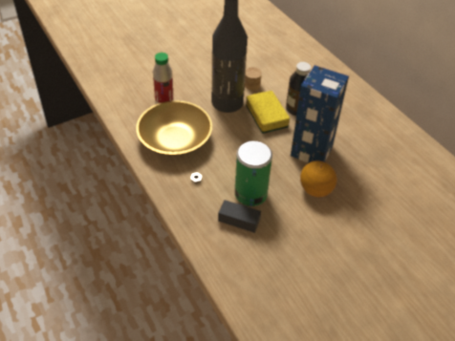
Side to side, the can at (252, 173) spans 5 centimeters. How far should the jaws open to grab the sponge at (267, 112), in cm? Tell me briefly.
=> 5.6 centimeters wide.
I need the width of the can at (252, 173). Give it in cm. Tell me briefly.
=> According to the information above, 5 centimeters.
